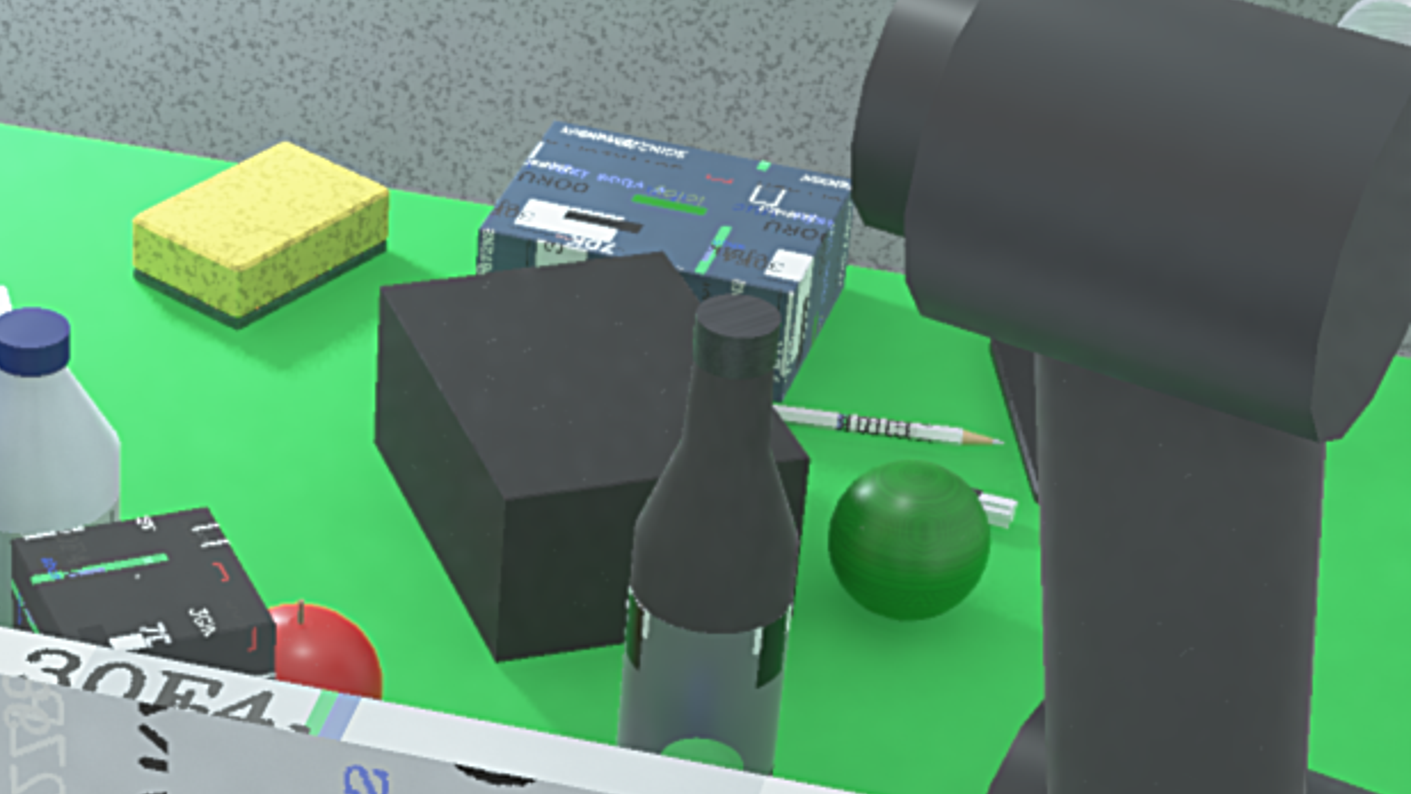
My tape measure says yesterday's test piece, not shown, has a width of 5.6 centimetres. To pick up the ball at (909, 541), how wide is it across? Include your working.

Depth ≈ 165.0 cm
Endpoints: (828, 540), (989, 540)
Apparent span = 989 - 828 = 161 px
Focal length ≈ 4050 px
True span = depth * apparent span / focal length = 165.0 * 161 / 4050 = 6.6 cm
